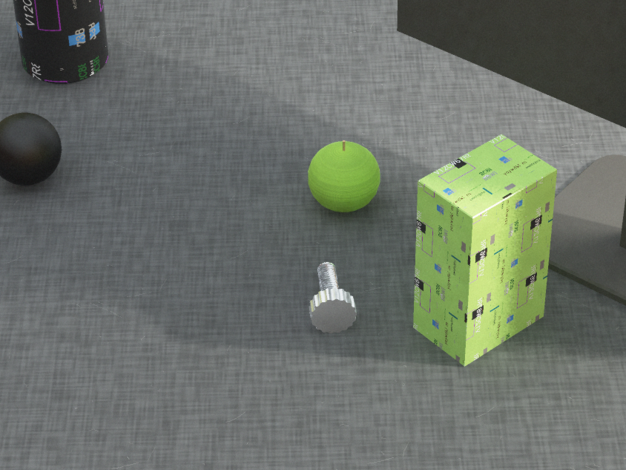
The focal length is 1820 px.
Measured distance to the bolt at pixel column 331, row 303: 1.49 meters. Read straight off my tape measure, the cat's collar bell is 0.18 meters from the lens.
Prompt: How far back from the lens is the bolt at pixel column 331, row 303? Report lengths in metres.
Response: 1.49 meters

